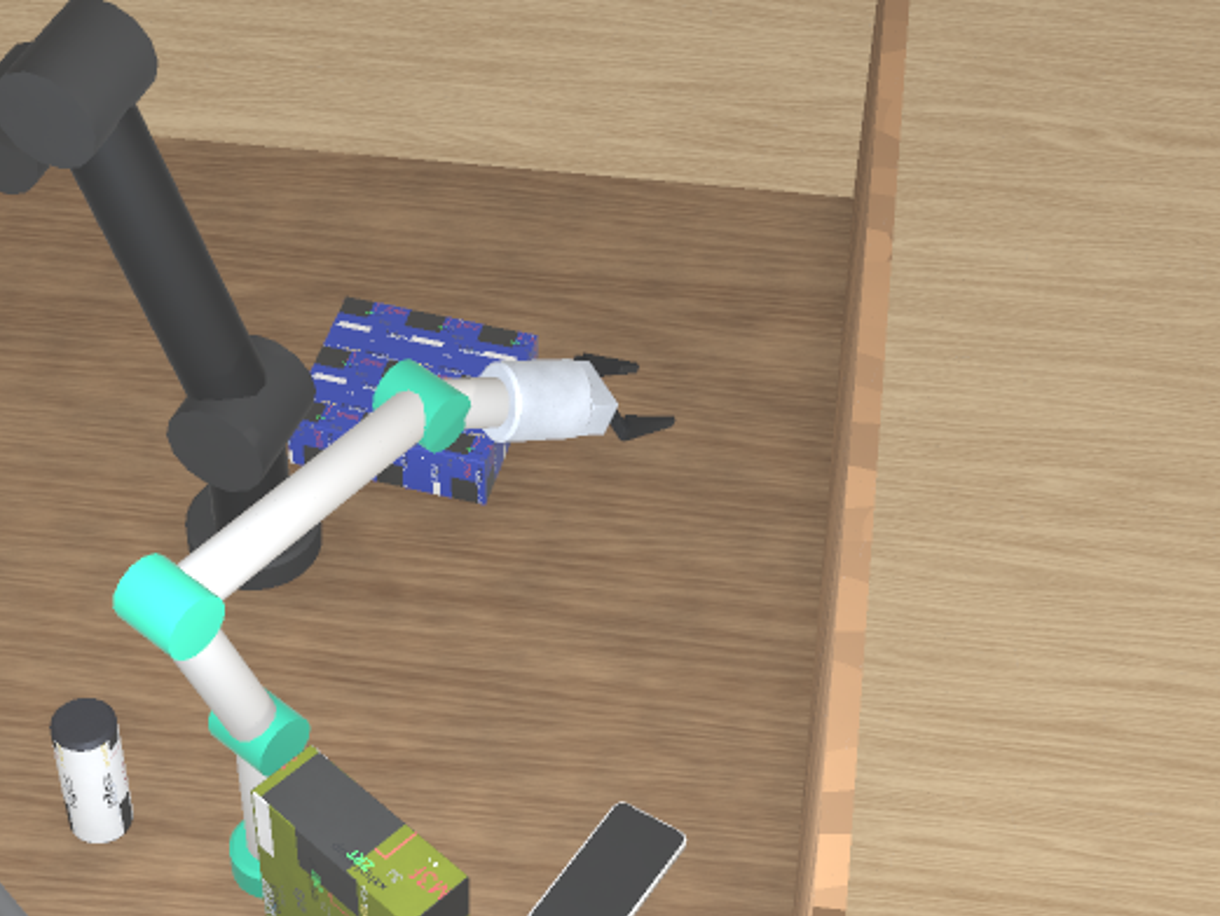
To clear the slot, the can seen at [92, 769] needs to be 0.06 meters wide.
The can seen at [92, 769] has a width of 0.05 meters.
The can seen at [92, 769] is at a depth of 2.22 meters.
